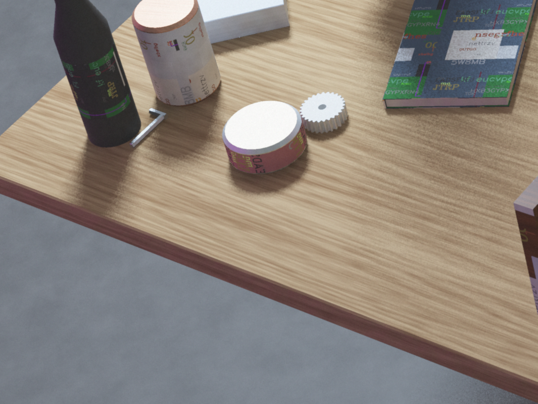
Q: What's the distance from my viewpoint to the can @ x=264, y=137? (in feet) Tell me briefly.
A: Around 8.6ft.
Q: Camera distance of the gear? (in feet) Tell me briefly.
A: Close to 8.7ft.
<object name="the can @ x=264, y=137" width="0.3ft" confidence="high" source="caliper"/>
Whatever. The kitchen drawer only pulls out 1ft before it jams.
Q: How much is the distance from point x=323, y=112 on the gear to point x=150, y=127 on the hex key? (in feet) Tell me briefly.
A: 0.7ft
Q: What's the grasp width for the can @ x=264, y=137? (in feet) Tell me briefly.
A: 0.3ft
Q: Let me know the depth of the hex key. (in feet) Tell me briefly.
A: It's 9.7ft away.
